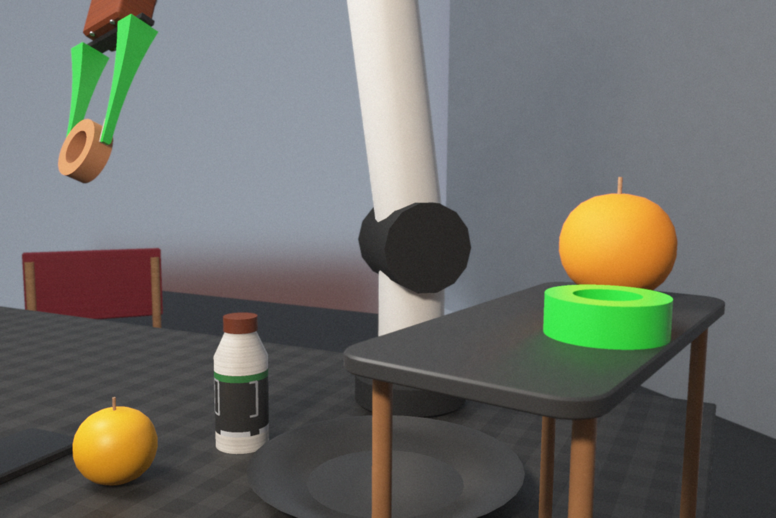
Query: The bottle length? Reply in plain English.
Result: Approximately 0.12 metres.
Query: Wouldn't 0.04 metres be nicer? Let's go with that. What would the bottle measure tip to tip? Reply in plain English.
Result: Maybe 0.12 metres.
